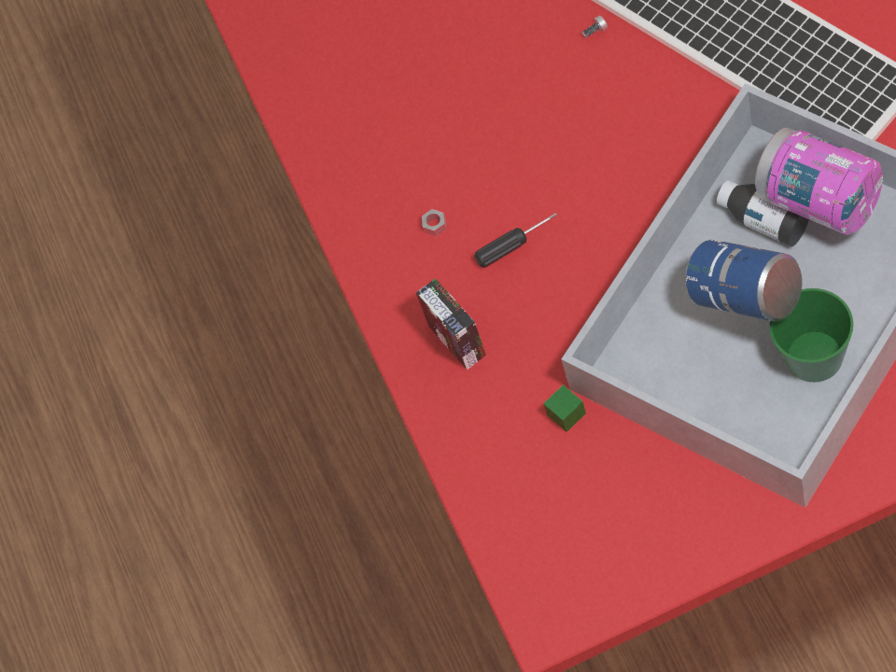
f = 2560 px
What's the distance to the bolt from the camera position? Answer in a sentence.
In camera coordinates, the bolt has a depth of 10 feet.

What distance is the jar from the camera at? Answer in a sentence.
Measured from the camera, the jar is 9.1 feet away.

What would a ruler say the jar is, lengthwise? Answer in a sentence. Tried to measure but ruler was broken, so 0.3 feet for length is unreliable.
The true length of the jar, not its pixel size, is 0.4 feet.

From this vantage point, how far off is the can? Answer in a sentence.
Along the camera's viewing axis, the can is 8.9 feet out.

